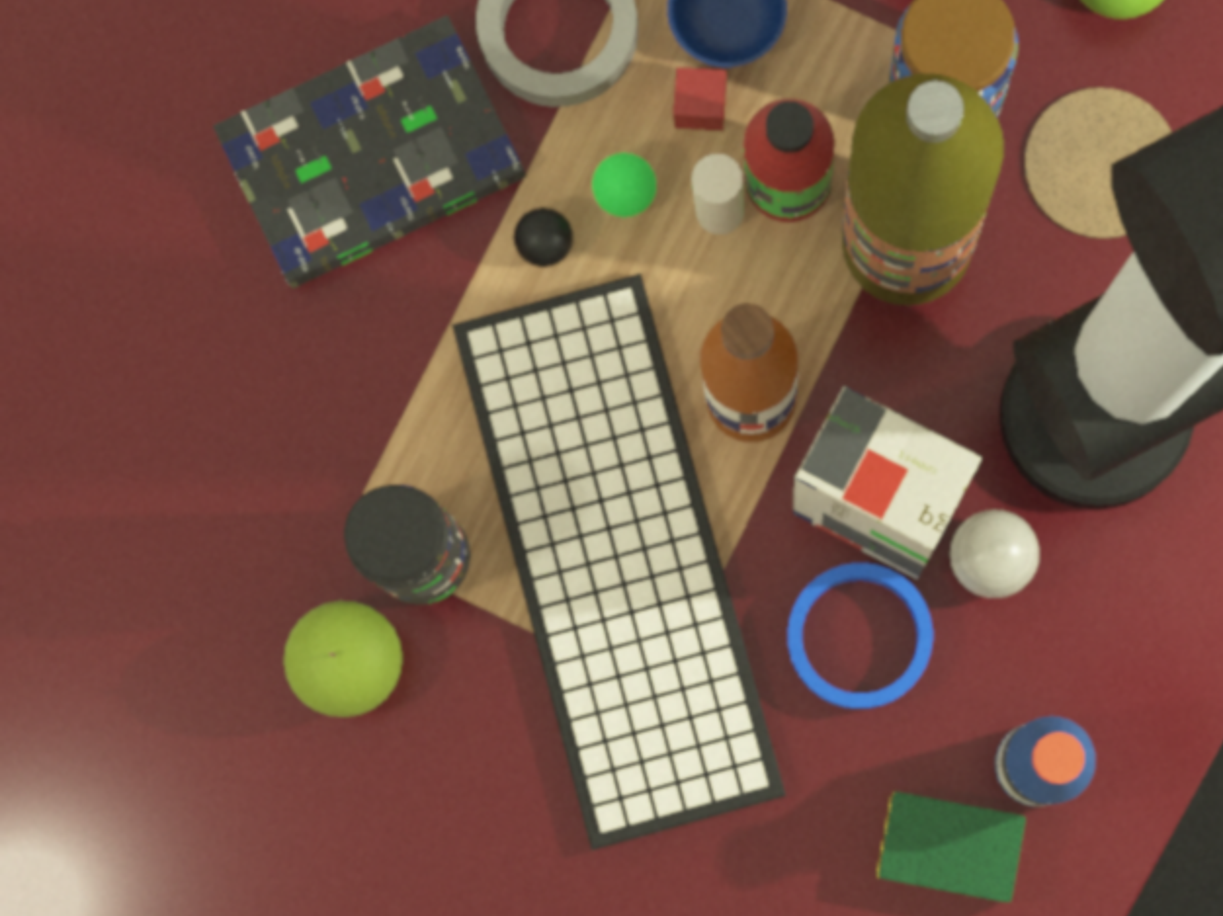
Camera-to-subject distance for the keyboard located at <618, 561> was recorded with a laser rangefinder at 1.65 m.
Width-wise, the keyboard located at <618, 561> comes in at 0.13 m.
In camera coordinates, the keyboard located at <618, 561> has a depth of 1.65 m.
